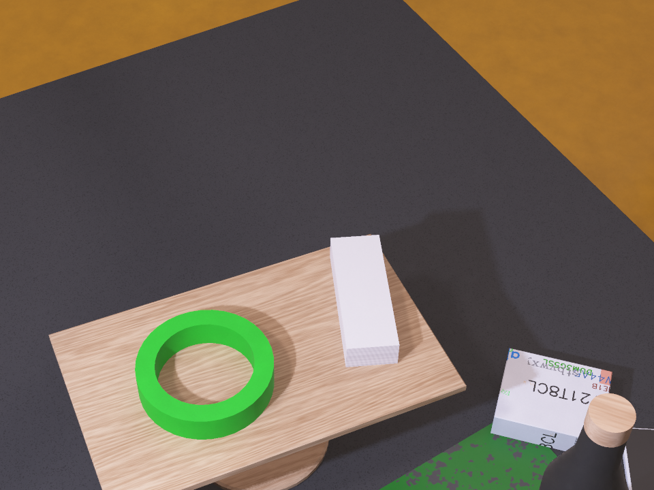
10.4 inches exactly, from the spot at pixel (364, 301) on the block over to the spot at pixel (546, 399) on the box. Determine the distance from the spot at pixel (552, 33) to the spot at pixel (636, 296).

104.6 inches

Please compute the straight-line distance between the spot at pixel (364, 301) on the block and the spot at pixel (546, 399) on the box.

10.4 inches

